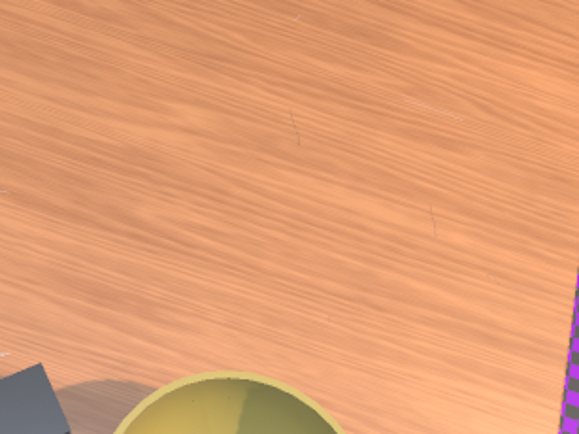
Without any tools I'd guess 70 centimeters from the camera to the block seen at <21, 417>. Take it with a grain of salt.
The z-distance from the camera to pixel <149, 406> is 31.4 centimeters.
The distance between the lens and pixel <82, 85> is 41.5 centimeters.
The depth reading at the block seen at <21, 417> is 30.6 centimeters.
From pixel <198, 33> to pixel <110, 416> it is 21.1 centimeters.
